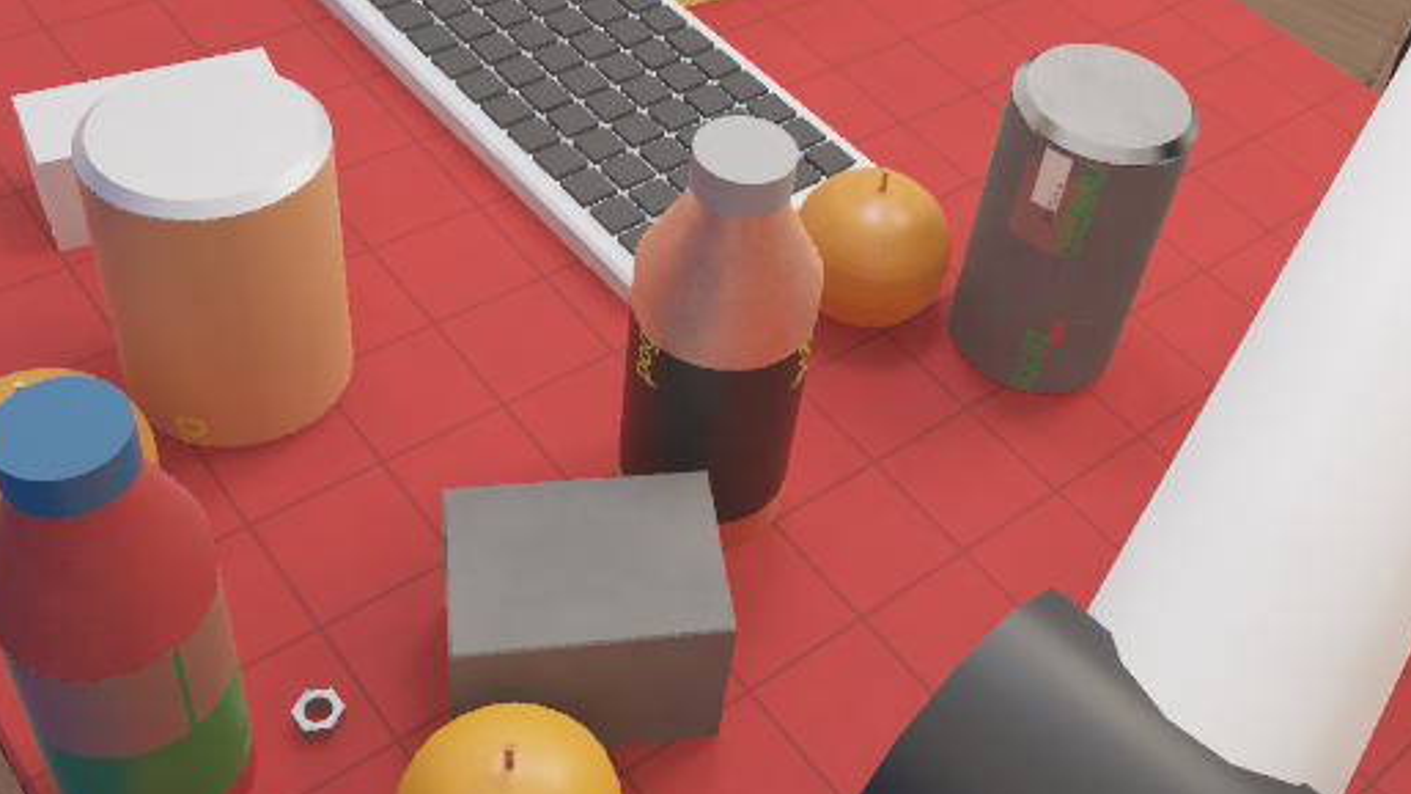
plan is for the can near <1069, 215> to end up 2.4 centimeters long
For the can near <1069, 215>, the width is 6.4 centimeters.
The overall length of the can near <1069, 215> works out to 13.1 centimeters.
